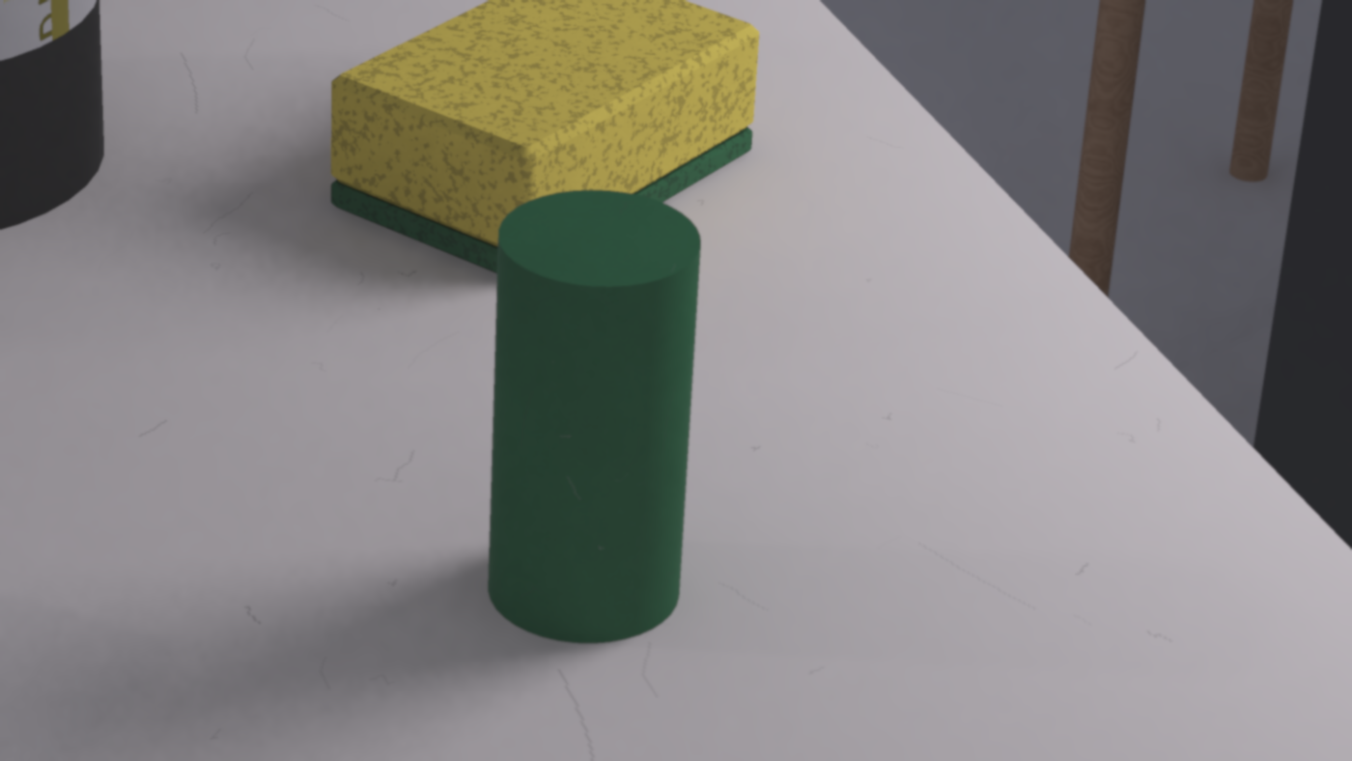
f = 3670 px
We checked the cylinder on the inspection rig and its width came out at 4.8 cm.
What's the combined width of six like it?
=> 28.8 cm
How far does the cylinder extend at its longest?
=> 11.2 cm
